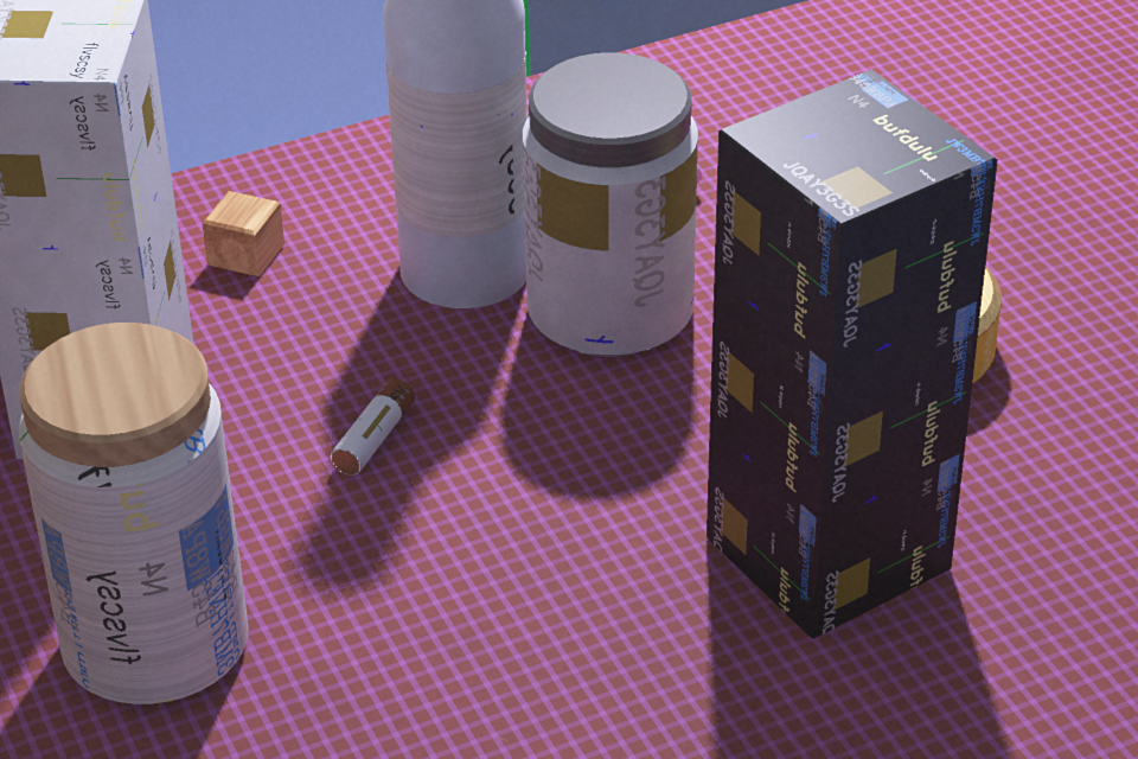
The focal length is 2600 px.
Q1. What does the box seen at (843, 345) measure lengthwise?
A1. Roughly 21.5 cm.

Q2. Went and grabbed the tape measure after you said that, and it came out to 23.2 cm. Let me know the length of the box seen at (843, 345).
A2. 23.2 cm.

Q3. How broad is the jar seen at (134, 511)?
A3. Roughly 7.5 cm.

